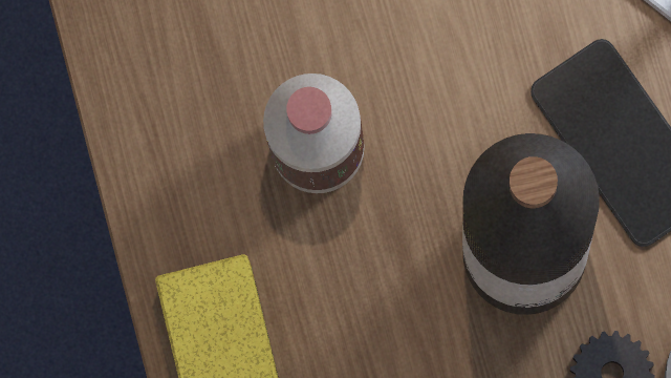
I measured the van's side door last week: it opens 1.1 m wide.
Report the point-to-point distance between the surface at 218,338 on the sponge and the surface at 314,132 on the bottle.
0.18 m.
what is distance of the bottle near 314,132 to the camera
2.4 m.
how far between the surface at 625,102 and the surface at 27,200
0.99 m.
